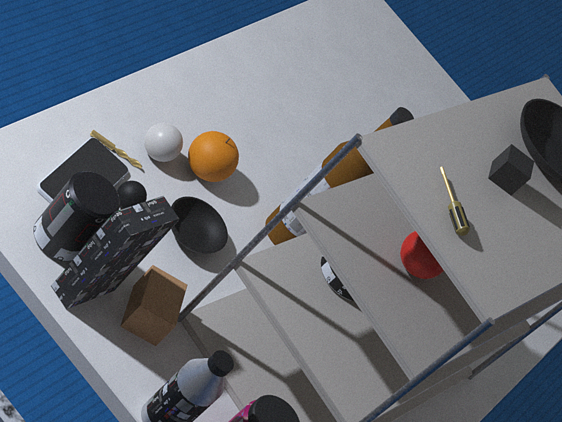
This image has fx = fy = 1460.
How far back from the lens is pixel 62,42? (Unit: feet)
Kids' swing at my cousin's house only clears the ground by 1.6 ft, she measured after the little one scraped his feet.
11.8
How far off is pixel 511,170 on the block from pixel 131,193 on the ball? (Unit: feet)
1.8
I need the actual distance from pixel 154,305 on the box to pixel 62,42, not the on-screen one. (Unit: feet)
6
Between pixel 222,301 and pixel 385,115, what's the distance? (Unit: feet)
2.1
